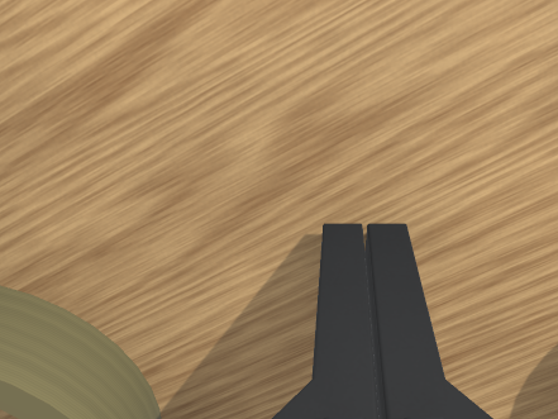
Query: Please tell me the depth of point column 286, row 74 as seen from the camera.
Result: 10.5 cm
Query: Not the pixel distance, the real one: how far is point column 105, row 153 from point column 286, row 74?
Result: 4.2 cm
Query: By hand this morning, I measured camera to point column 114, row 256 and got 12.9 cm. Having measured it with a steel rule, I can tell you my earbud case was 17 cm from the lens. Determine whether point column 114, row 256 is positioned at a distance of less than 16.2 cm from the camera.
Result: yes
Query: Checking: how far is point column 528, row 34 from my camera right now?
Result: 9.7 cm
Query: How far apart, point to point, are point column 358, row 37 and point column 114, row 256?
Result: 7.4 cm
